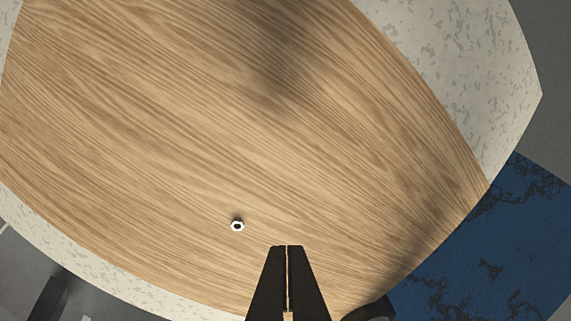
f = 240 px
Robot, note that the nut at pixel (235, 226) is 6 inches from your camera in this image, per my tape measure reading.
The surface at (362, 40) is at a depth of 4.5 inches.
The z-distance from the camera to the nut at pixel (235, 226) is 6 inches.
